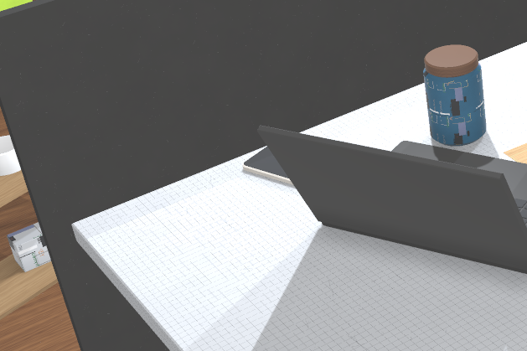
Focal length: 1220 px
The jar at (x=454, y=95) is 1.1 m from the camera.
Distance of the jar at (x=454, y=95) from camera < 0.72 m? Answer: Nope
